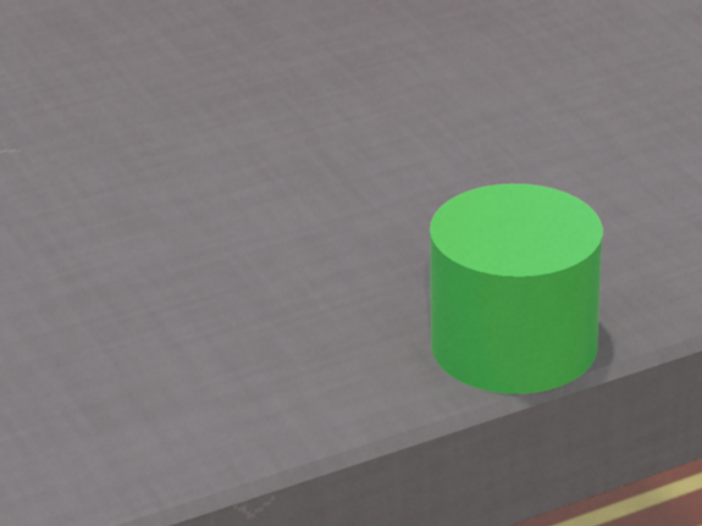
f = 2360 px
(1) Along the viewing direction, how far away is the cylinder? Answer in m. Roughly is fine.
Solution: 0.41
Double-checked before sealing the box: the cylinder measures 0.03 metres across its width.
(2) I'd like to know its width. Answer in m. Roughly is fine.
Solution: 0.03
